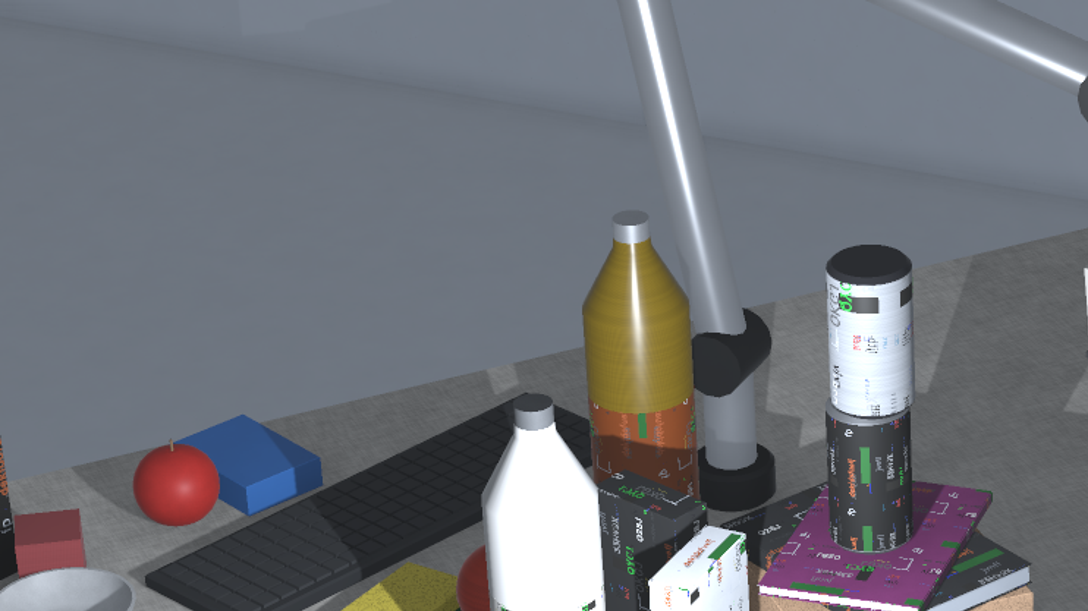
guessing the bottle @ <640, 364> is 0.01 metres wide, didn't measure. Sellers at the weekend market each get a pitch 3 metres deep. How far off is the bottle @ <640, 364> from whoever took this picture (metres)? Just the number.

3.65

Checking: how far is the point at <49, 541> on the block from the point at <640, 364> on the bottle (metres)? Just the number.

0.52

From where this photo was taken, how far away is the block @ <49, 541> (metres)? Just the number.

3.71

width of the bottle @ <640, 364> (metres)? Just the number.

0.09

